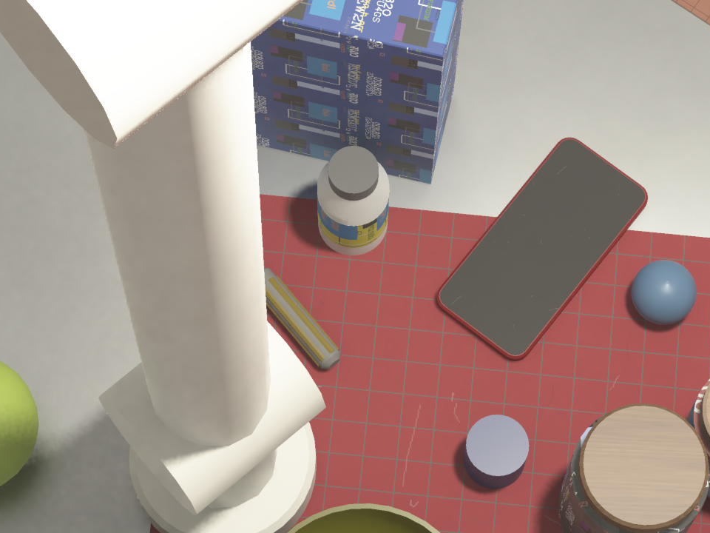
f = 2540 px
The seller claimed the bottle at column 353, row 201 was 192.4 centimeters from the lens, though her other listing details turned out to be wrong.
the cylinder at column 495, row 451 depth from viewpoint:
151.2 centimeters
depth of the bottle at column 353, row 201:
151 centimeters
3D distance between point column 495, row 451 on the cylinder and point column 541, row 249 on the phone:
14.2 centimeters
